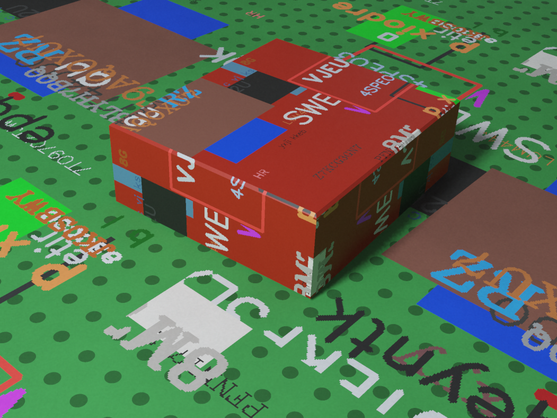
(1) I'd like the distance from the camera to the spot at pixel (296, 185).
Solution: 21.3 cm.
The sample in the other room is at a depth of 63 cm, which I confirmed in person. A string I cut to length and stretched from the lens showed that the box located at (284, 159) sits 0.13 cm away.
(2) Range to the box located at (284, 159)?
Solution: About 22.3 cm, going by the photo. Is 0.13 cm a typo?
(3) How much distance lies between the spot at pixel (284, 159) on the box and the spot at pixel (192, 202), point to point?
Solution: 2.9 cm.
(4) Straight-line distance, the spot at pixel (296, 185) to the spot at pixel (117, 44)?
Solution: 16.7 cm.
